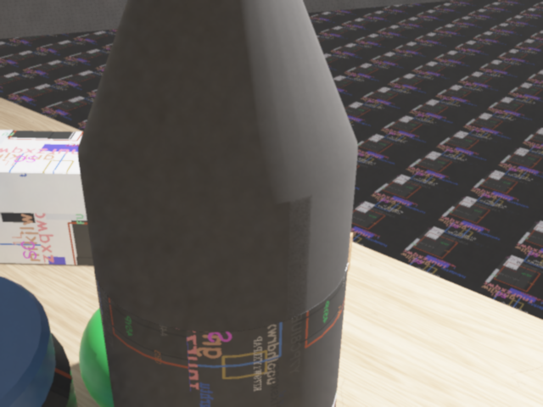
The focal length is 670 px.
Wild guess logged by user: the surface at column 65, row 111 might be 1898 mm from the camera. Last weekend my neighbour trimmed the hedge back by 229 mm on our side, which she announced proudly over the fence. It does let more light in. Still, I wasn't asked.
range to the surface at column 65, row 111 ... 2255 mm.
